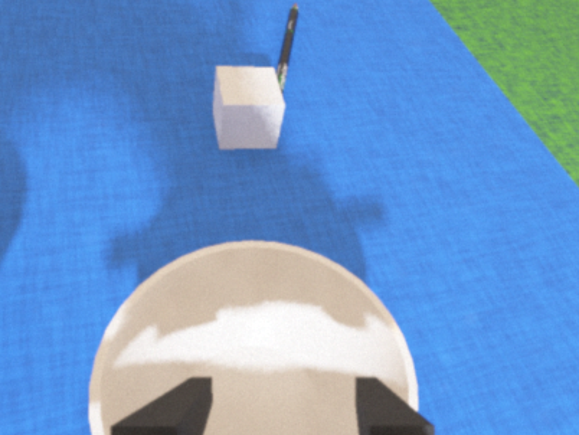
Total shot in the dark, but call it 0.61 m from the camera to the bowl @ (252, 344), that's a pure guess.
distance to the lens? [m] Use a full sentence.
Measured from the camera, the bowl @ (252, 344) is 0.23 m away.
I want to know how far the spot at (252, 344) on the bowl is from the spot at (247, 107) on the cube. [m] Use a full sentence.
The direct distance between the spot at (252, 344) on the bowl and the spot at (247, 107) on the cube works out to 0.129 m.
